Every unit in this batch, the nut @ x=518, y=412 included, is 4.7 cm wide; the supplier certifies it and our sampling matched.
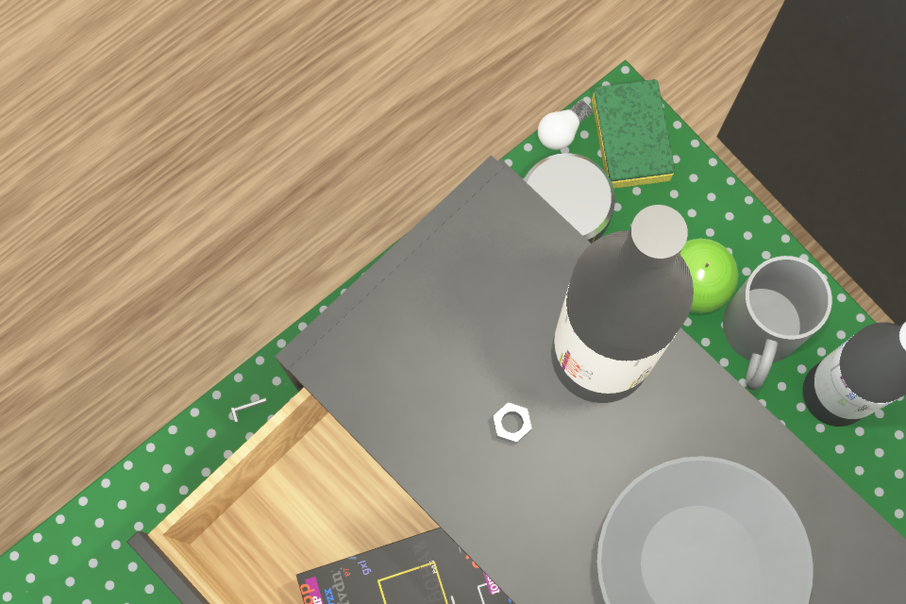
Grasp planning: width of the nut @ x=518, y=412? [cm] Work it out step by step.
Actual span = 4.7 cm (as stated)
No estimate is needed, so the answer is 4.7 cm.
